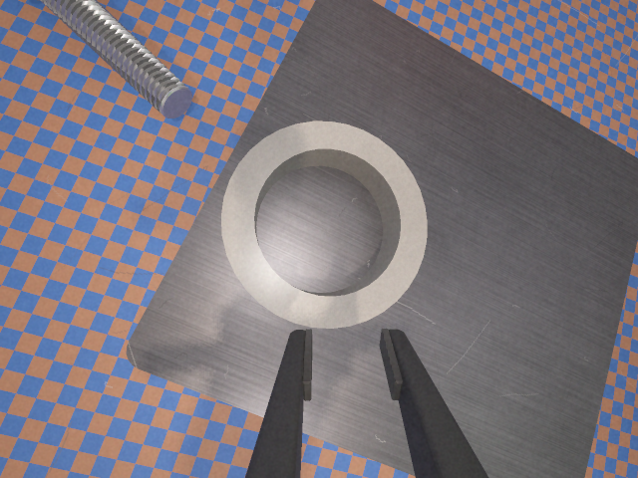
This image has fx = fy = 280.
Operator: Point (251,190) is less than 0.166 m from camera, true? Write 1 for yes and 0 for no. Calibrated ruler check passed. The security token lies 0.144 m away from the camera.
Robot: 1
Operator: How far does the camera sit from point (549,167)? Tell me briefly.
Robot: About 0.2 m.
